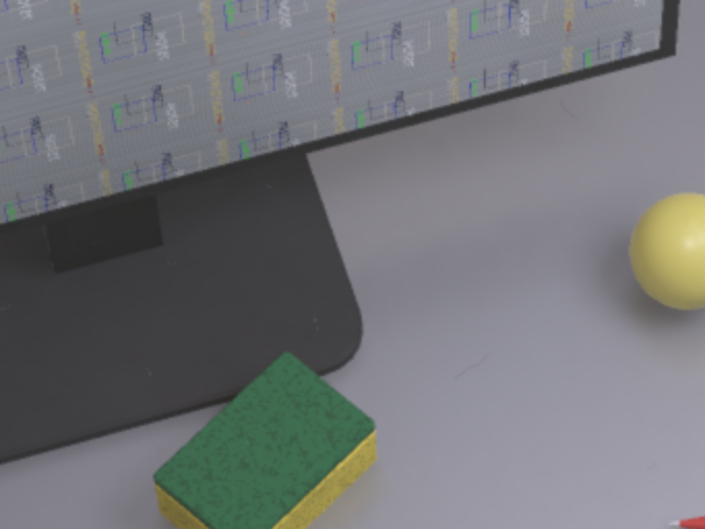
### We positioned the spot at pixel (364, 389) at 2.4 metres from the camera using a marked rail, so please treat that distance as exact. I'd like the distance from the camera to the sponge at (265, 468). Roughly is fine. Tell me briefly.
2.3 metres.

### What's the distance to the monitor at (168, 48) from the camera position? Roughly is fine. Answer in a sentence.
The depth is 2.2 metres.

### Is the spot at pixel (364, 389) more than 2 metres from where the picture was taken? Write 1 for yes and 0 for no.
1

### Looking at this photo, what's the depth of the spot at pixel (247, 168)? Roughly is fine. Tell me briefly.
2.4 metres from the camera.

